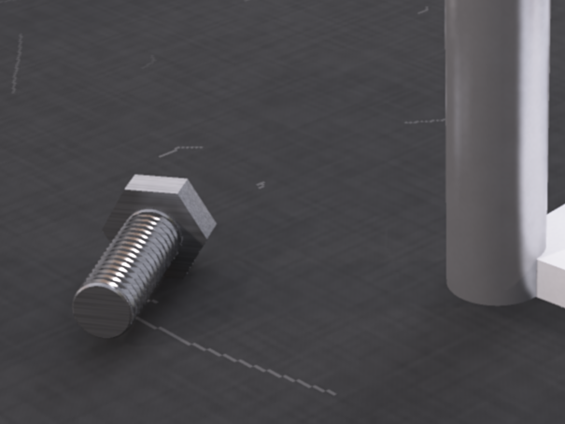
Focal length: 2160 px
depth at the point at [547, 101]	16 inches
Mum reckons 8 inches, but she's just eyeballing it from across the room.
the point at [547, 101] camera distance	16 inches
